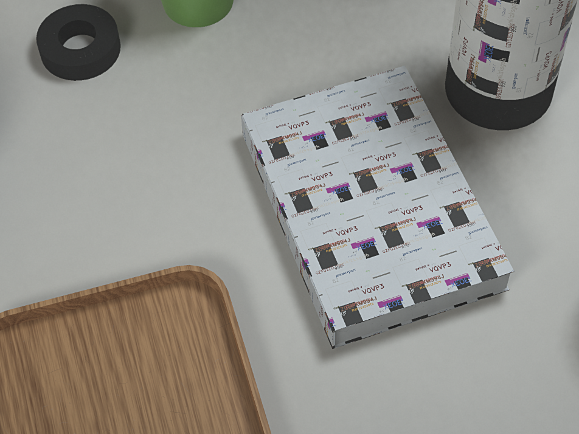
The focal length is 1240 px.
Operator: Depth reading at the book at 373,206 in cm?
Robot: Roughly 92.5 centimeters.
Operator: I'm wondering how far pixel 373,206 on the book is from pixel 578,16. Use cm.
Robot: Roughly 27.9 centimeters.
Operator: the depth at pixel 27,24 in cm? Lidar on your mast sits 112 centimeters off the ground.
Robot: Roughly 106.6 centimeters.
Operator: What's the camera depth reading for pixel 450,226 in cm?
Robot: Roughly 91.4 centimeters.
